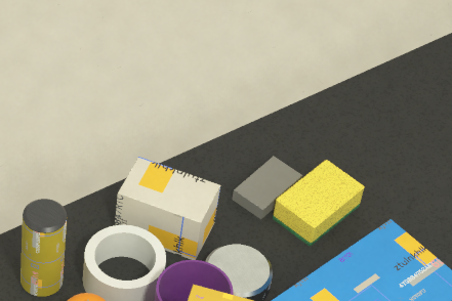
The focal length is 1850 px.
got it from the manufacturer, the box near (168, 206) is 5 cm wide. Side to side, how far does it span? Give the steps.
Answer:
True span ≈ 5.0 cm (from the question)
So the width is 5.0 cm.
